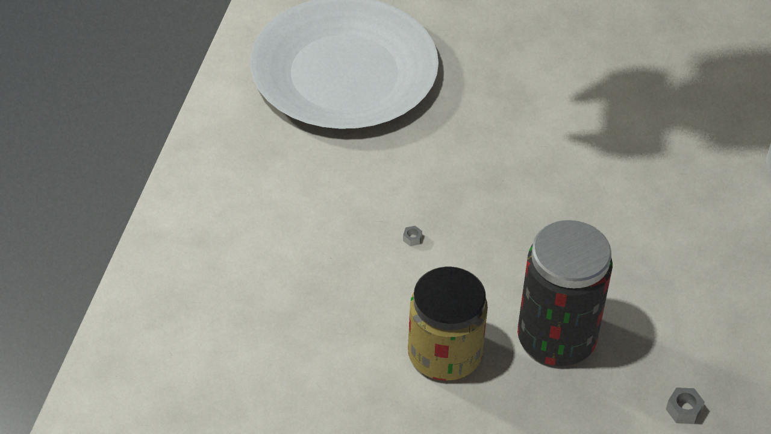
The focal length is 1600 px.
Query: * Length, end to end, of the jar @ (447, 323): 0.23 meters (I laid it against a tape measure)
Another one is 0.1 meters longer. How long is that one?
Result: 0.33 meters
